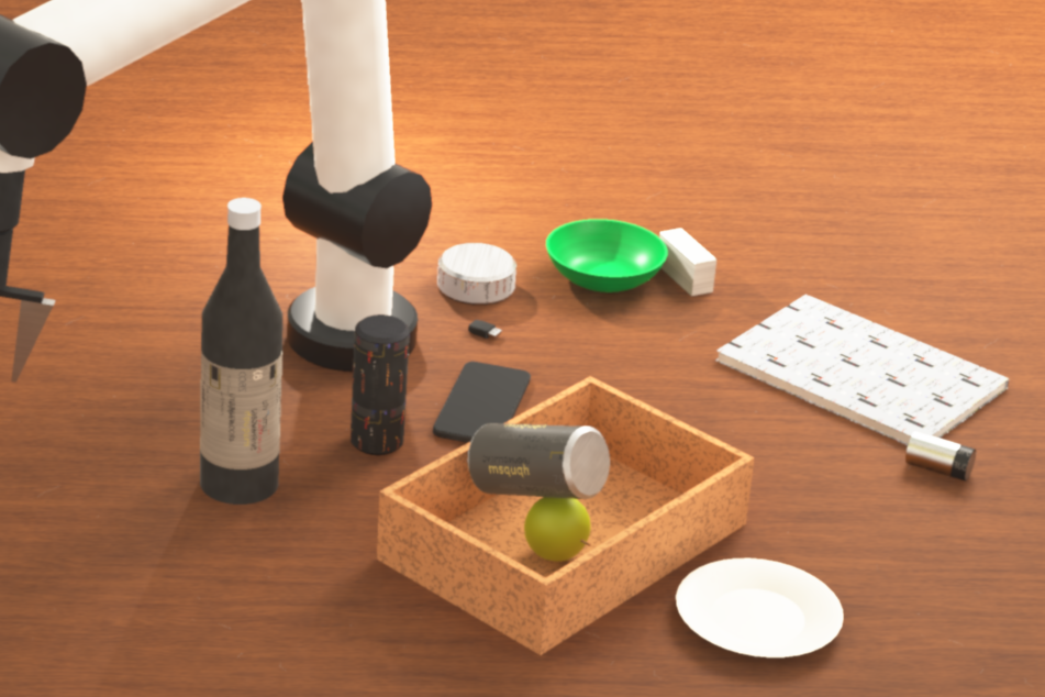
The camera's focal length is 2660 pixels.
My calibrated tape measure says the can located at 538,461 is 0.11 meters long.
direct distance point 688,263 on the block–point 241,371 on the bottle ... 0.55 meters
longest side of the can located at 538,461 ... 0.11 meters
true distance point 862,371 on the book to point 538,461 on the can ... 0.42 meters
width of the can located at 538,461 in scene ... 0.05 meters
